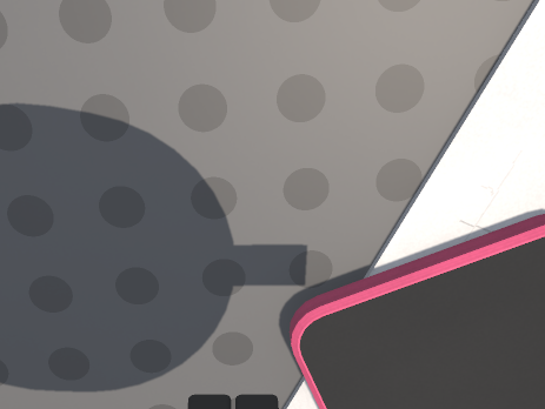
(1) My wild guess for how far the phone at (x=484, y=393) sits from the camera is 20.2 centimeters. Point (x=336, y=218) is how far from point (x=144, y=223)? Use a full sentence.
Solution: The direct distance between point (x=144, y=223) and point (x=336, y=218) works out to 4.6 centimeters.
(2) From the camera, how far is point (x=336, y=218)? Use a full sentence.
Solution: Point (x=336, y=218) is at a depth of 16.2 centimeters.
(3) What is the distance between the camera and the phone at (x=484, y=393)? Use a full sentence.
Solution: The distance between the lens and the phone at (x=484, y=393) is 17.4 centimeters.
